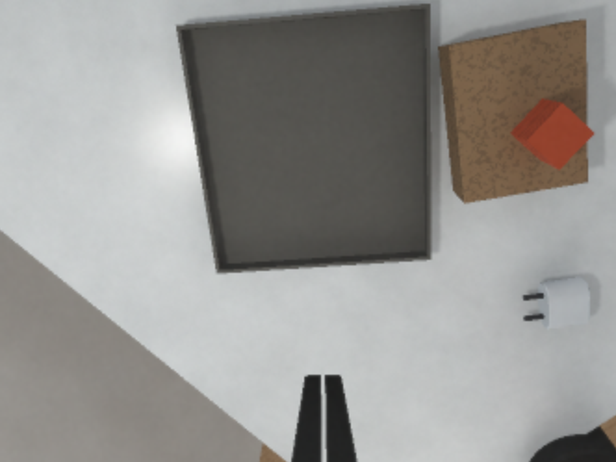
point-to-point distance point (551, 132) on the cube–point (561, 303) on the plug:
15 centimetres
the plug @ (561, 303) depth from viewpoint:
37 centimetres
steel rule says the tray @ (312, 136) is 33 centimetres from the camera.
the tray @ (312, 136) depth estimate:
33 centimetres
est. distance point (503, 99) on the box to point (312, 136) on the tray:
12 centimetres
